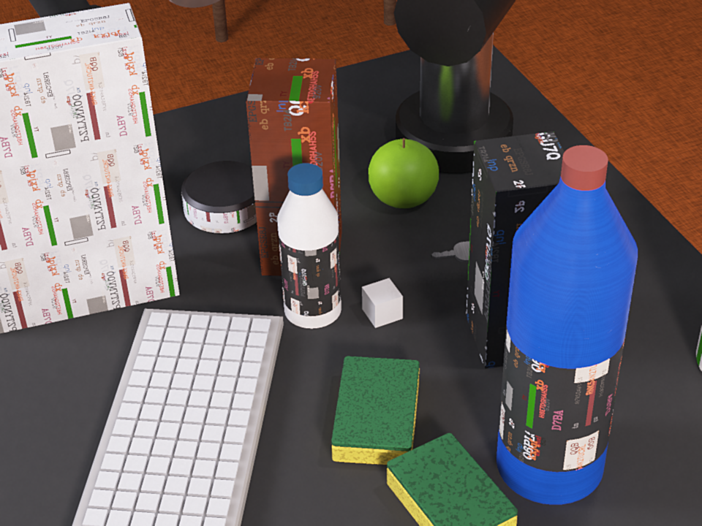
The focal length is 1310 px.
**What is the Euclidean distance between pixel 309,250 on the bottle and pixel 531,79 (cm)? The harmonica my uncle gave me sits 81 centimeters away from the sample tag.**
~171 centimeters

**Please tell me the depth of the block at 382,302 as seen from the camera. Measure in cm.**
~119 centimeters

